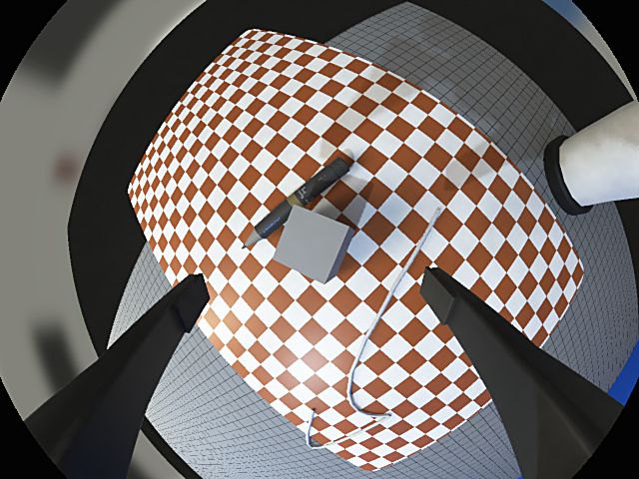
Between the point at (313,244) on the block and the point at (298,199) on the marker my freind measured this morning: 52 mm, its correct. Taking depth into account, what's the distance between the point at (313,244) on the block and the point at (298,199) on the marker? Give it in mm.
52 mm
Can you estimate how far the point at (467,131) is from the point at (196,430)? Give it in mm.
595 mm
